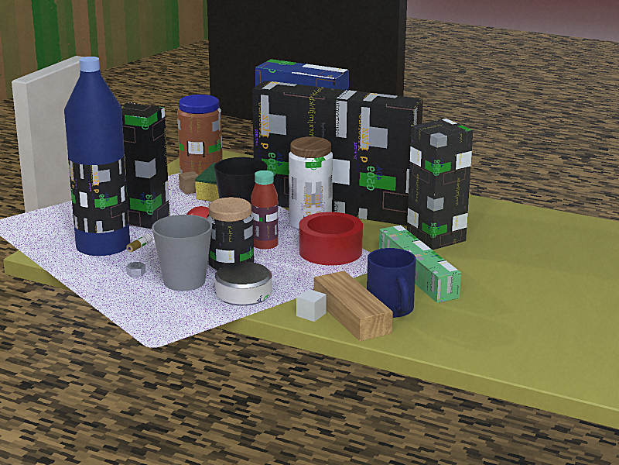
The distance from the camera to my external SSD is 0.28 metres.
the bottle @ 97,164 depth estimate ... 1.78 metres
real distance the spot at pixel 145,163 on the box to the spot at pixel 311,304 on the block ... 0.43 metres
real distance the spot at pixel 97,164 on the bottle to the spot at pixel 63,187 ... 1.71 metres
